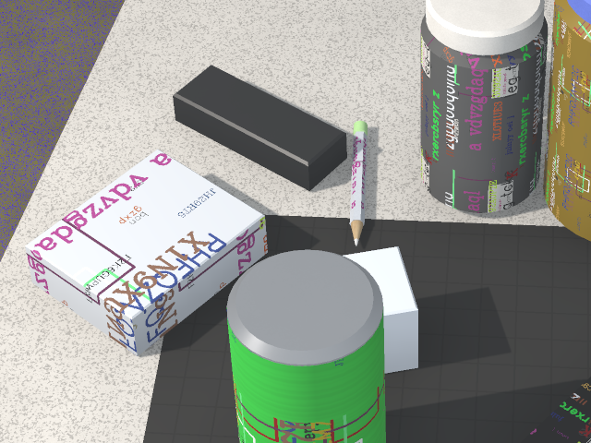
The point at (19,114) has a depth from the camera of 206.4 cm.
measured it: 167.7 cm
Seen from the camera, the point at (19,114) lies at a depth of 167.7 cm.
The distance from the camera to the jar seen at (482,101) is 80.2 cm.
